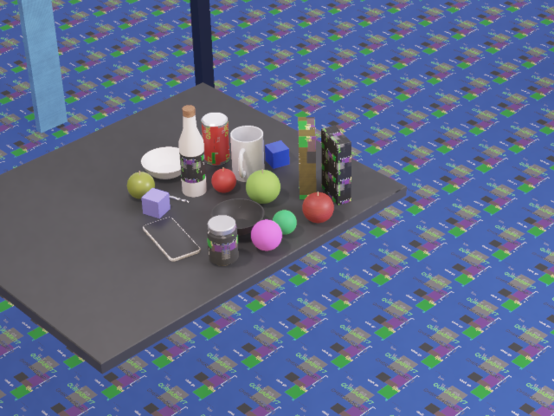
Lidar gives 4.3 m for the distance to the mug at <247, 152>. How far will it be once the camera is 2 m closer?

Going by the figure you gave, it's 2.3 m.

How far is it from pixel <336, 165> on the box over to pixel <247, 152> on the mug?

It comes to 0.33 m.

